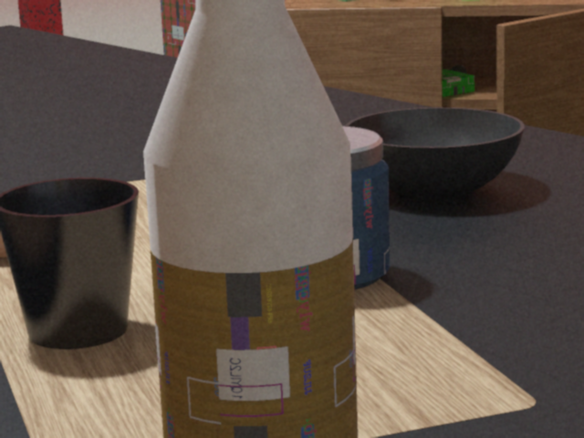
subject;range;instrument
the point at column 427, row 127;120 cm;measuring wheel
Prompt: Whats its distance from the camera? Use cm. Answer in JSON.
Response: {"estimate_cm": 120}

